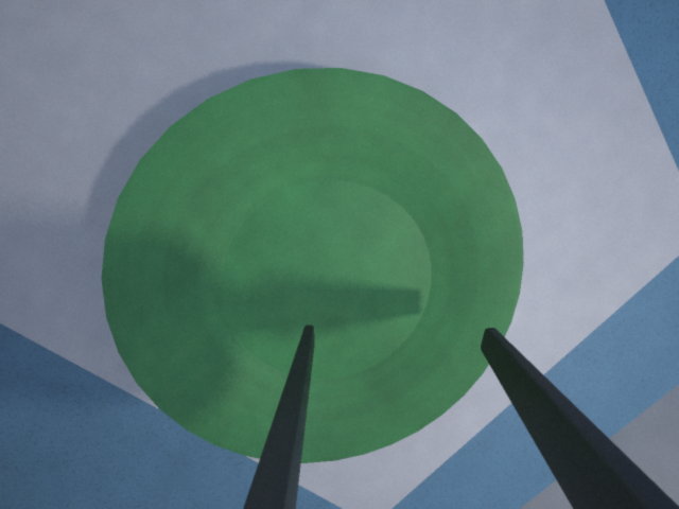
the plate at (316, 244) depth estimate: 16.3 centimetres
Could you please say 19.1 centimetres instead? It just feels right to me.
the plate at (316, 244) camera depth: 16.3 centimetres
